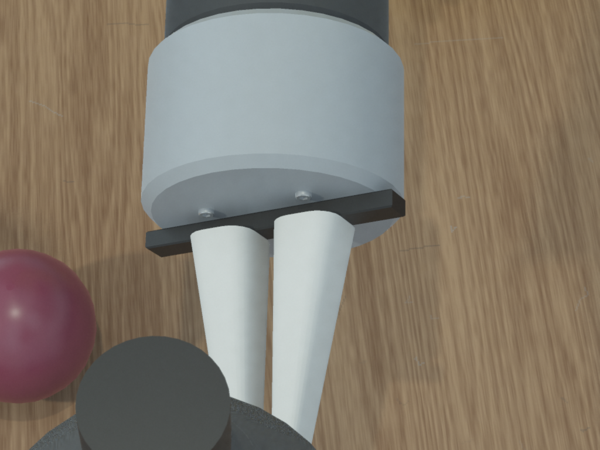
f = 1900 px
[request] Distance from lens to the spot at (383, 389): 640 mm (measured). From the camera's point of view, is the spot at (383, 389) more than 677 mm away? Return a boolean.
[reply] False
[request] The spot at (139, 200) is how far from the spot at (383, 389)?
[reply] 114 mm
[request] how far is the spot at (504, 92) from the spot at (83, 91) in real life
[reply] 156 mm
